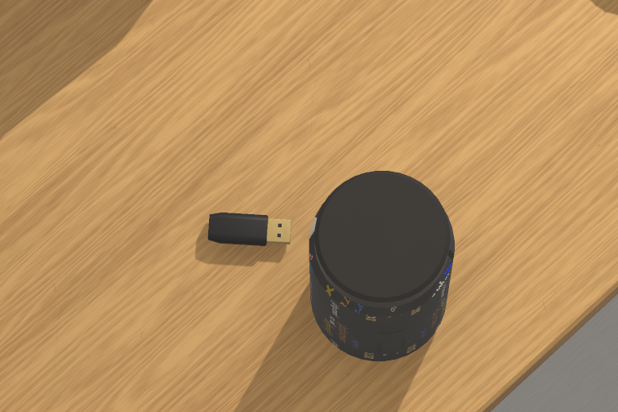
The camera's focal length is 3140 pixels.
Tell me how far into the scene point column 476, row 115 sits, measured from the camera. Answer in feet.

about 5.3 ft

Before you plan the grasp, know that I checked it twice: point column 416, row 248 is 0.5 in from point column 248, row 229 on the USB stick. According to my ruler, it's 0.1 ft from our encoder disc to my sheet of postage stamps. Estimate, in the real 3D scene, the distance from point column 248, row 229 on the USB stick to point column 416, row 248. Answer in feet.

I think there's been a mix-up: it looks like 0.5 ft, not 0.5 in.

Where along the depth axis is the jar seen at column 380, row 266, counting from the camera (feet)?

about 4.8 ft

